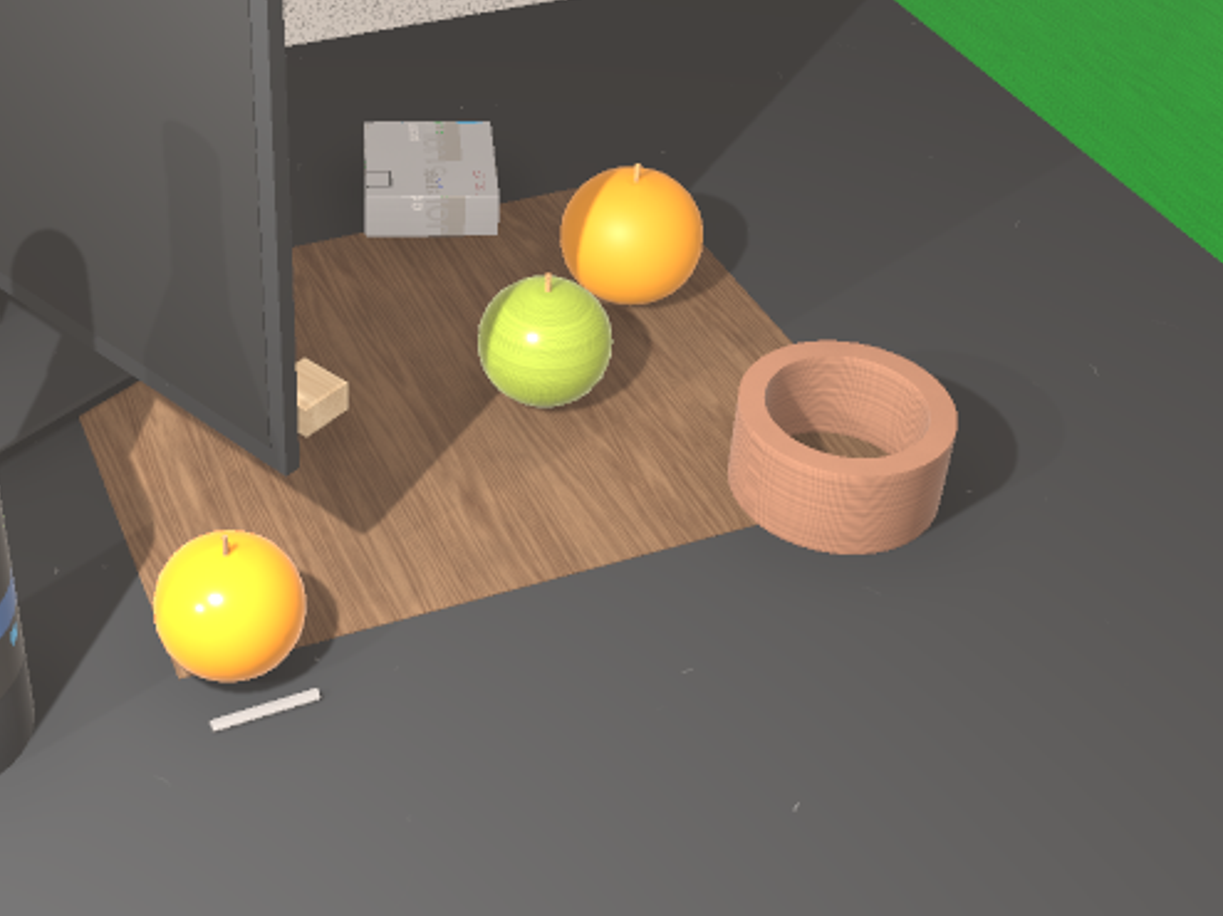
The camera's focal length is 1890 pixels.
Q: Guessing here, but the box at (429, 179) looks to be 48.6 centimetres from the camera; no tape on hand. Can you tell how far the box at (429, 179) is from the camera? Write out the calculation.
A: Actual size ≈ 7.5 cm
Opposite edges: (365, 179), (496, 179)
Size in pixels = 496 − 365 = 131 px
Depth = focal length × actual size / size in pixels = 1890 × 7.5 / 131 = 108.2 cm
